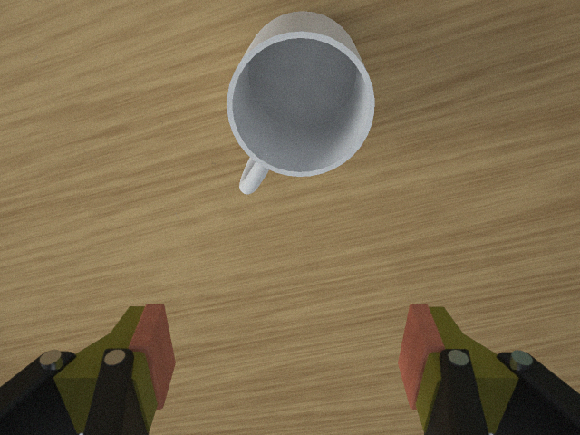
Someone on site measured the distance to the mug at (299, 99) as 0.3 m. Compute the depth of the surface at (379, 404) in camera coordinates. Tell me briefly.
0.491 m.
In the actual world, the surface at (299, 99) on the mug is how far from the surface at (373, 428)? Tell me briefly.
0.413 m
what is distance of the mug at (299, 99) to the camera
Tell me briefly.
I'll go with the given 0.3 m.
